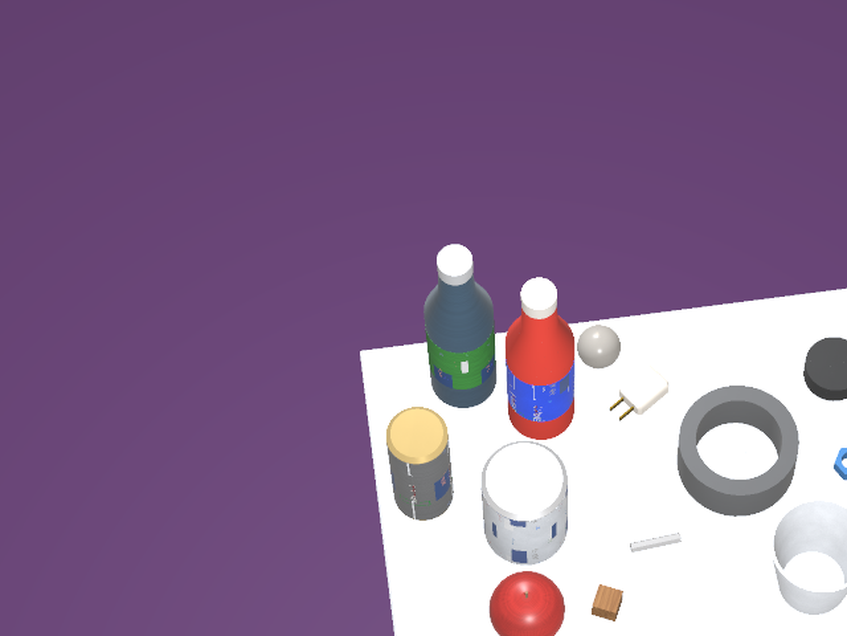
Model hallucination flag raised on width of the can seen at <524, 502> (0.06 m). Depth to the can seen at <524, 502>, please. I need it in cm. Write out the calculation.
Actual size ~ 7.2 cm
Endpoints: (482, 503), (567, 503)
Size in pixels = 567 - 482 = 85 px
Focal length ~ 2810 px
Distance = focal length * actual size / size in pixels = 2810 * 7.2 / 85 = 238.0 cm
